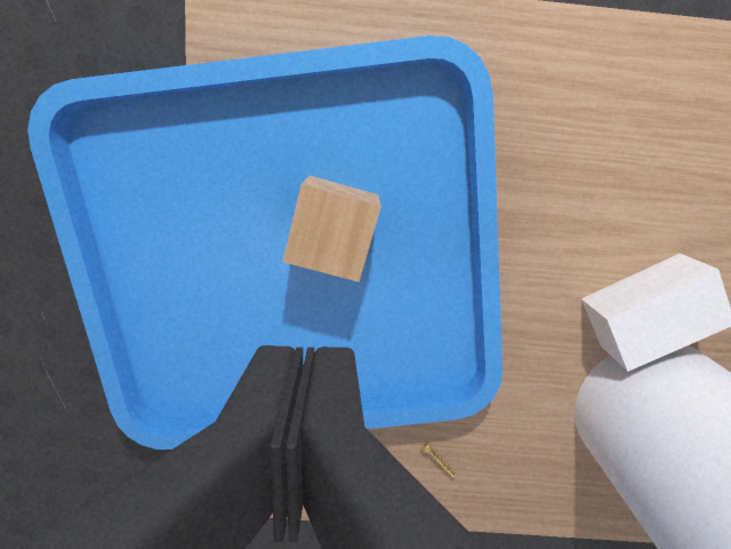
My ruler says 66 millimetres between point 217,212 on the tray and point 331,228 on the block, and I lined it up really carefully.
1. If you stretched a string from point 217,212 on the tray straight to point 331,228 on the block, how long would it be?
From point 217,212 on the tray to point 331,228 on the block it is 66 millimetres.
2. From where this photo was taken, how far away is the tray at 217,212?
The camera depth at the tray at 217,212 is 238 millimetres.
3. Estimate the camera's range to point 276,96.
The depth of point 276,96 is 223 millimetres.
